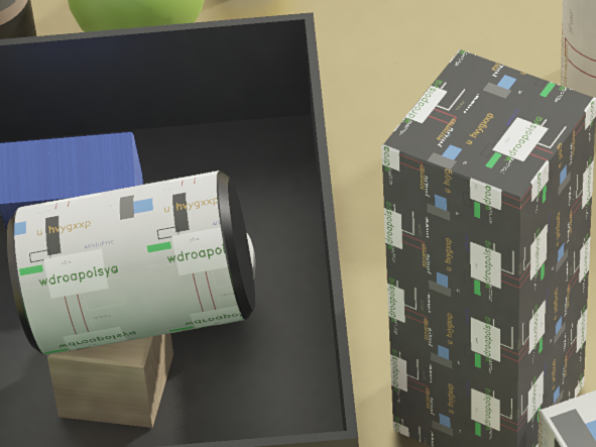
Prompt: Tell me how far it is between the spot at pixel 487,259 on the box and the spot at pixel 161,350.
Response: 8 in

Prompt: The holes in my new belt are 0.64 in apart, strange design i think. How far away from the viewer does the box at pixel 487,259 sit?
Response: 46 in

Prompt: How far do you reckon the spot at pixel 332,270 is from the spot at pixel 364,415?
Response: 3 in

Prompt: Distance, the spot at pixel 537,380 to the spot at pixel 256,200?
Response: 9 in

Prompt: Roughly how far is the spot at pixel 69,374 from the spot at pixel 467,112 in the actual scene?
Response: 10 in

